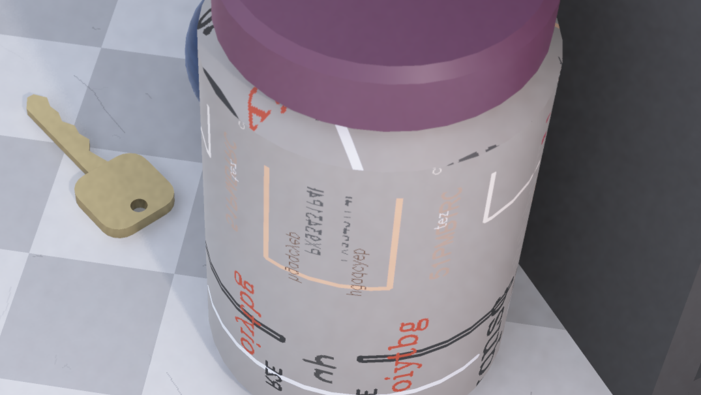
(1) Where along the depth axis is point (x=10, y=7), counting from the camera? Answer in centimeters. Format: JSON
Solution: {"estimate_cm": 39.7}
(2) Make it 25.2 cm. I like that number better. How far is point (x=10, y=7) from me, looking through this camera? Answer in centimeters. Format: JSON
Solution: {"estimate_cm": 39.7}
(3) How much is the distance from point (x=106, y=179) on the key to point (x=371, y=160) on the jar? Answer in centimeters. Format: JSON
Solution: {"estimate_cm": 12.3}
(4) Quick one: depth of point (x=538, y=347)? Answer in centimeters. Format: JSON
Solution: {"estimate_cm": 33.6}
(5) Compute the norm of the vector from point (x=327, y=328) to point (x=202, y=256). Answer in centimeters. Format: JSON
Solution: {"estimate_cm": 6.9}
